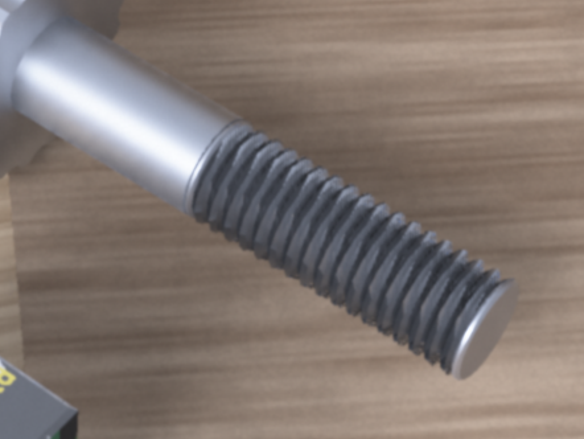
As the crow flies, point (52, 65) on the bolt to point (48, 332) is 3.7 cm.
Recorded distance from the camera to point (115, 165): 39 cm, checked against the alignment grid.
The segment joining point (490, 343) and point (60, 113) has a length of 7 cm.
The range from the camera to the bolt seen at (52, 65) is 39 cm.
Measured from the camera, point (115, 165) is 39 cm away.
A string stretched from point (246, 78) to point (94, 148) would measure 4.4 cm.
